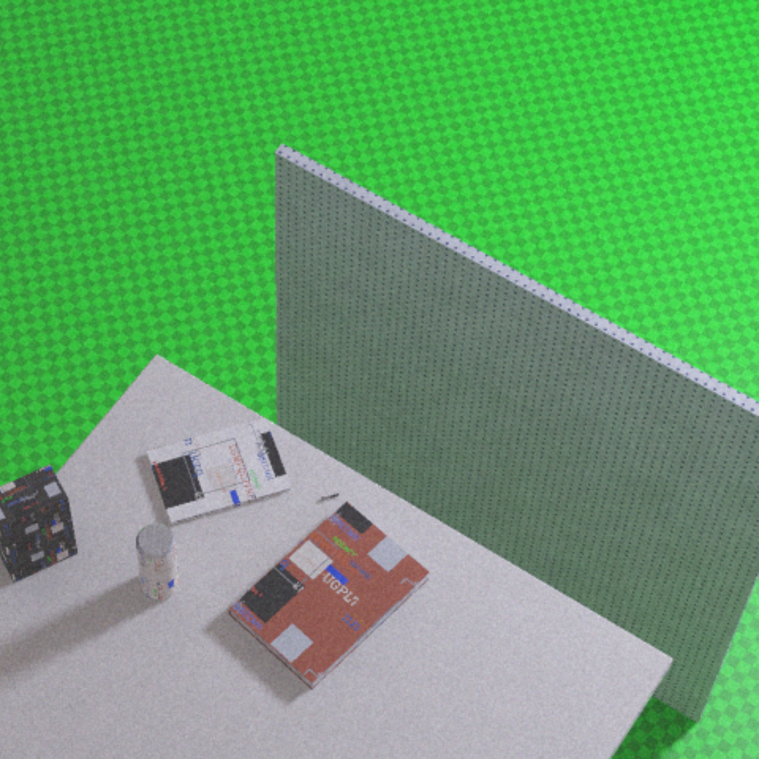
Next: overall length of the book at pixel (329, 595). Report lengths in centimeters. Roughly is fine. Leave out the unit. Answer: 23
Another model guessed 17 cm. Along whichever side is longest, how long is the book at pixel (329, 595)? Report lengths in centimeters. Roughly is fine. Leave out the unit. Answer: 23
